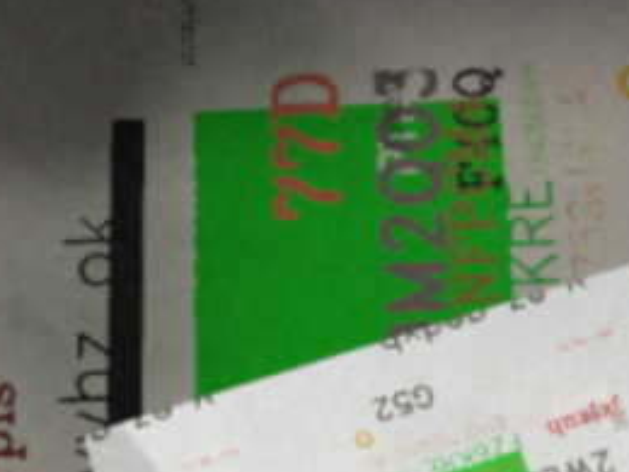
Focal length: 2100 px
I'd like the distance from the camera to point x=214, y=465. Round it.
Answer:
75 centimetres or so.
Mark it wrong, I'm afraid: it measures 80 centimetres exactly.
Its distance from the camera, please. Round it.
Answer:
The depth is 80 centimetres.
